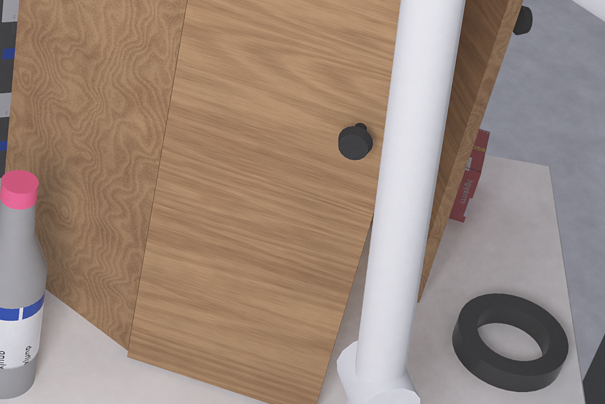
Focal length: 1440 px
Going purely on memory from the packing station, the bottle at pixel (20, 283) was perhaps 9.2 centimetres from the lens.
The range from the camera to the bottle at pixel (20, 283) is 120.8 centimetres.
